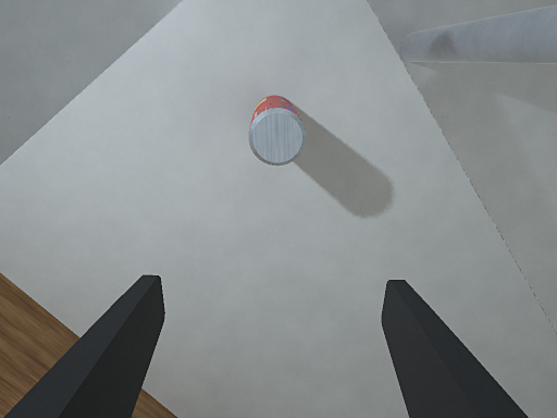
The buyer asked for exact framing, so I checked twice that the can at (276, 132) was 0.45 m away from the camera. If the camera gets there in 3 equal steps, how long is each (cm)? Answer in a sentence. Going by the figure you gave, it's 15 cm.
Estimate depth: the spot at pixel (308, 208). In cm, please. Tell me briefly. Depth: 68.6 cm.
